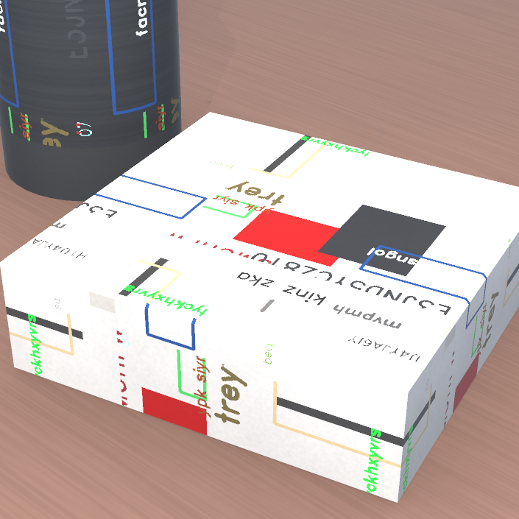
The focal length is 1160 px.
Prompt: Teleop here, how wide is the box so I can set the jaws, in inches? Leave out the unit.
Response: 3.5

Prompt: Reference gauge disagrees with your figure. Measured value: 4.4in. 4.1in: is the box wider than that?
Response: yes

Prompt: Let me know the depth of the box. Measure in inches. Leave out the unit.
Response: 10.4

